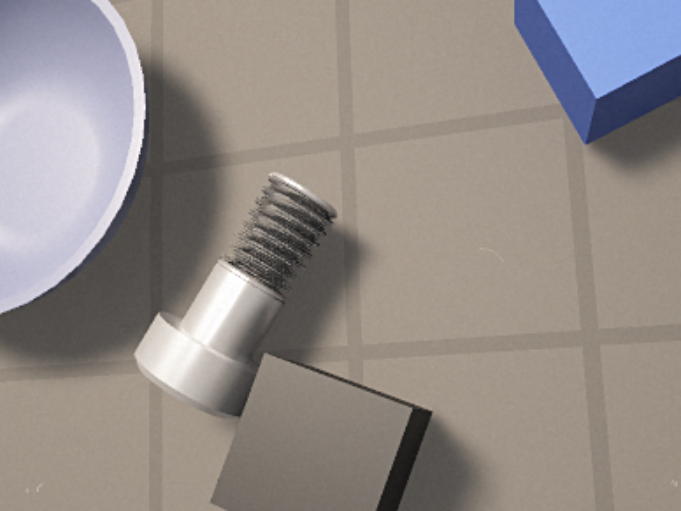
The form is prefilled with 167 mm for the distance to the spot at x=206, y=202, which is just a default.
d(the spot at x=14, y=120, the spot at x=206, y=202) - 70 mm
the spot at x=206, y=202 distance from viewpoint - 191 mm
